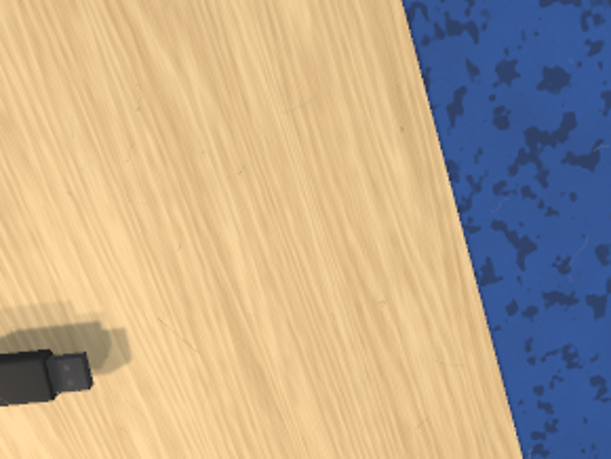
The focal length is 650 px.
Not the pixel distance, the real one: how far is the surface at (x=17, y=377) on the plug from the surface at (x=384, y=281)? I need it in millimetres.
approximately 122 millimeters
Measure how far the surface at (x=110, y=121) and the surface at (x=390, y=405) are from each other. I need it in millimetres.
approximately 128 millimeters
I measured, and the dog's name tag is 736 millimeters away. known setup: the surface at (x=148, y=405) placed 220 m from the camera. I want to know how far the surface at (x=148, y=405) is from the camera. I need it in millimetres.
I think there's been a mix-up: it looks like 220 millimeters, not 220 m.
